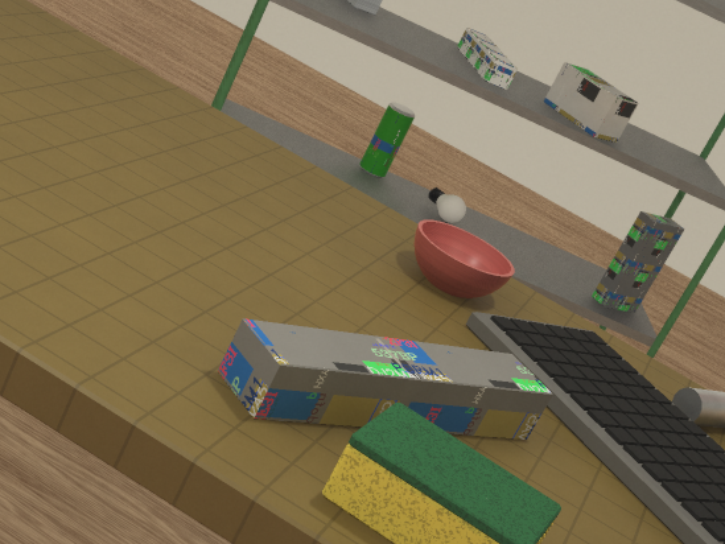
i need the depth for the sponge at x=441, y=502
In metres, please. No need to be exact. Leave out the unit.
0.69
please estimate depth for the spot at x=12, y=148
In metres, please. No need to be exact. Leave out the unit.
0.94
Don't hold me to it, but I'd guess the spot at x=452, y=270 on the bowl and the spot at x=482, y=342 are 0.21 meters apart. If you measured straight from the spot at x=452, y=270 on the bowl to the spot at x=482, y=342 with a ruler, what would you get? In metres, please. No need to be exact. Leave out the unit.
0.06
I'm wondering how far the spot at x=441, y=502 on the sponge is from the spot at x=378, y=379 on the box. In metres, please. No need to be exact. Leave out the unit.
0.12
